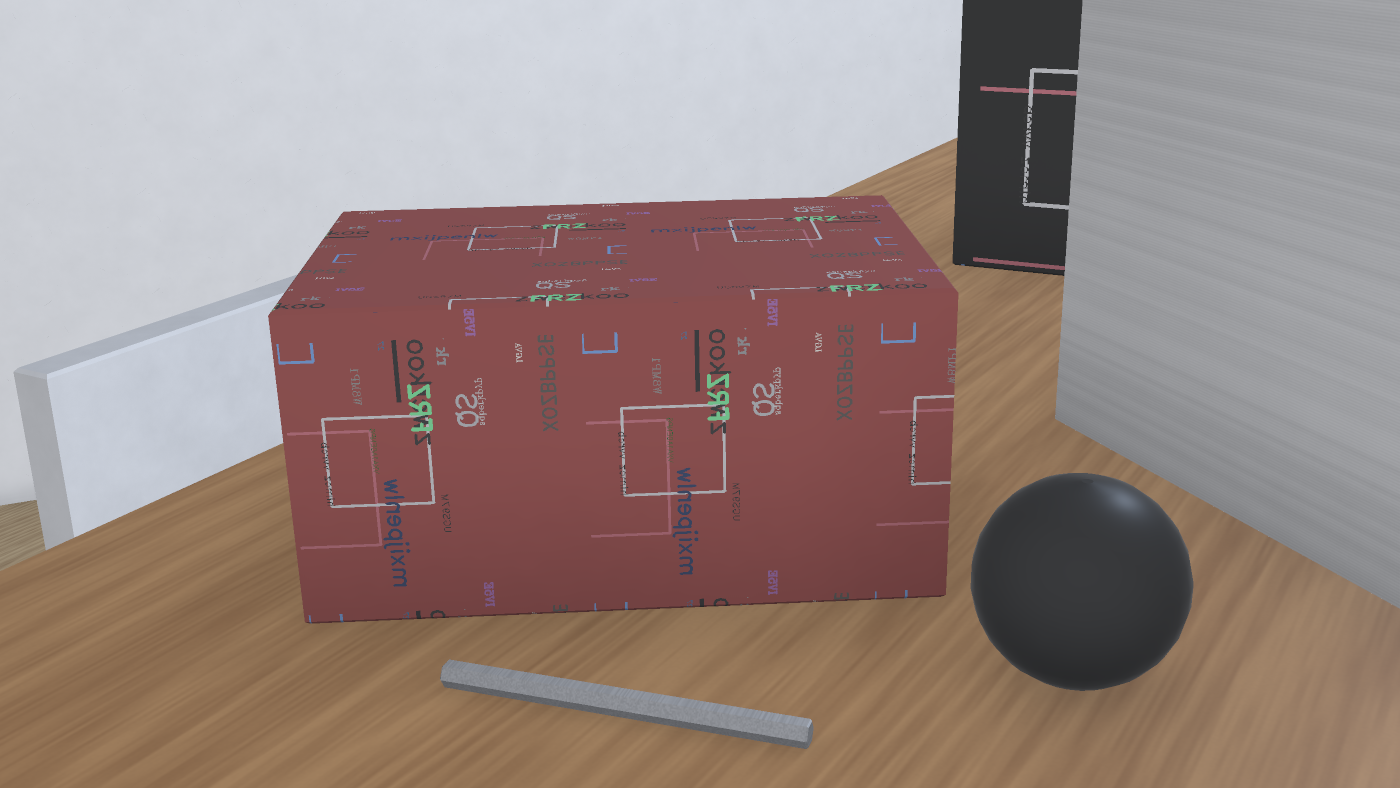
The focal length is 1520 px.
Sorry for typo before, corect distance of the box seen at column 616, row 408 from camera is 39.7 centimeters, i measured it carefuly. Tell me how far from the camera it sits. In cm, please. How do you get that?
Depth = 39.7 cm (given)
So the depth is 39.7 cm.
